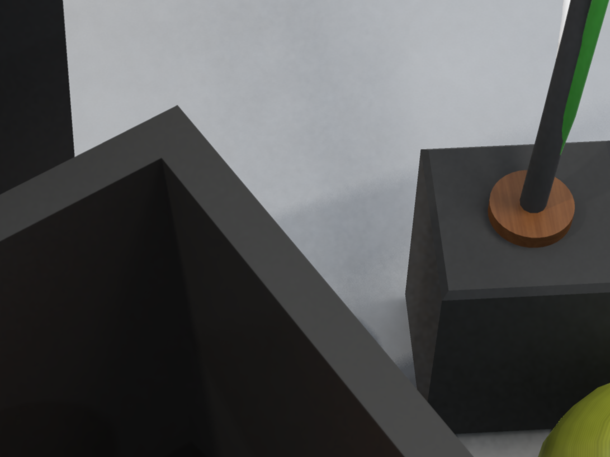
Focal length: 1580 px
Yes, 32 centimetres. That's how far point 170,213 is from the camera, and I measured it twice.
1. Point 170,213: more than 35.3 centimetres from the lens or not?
No
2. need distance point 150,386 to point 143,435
About 2 centimetres
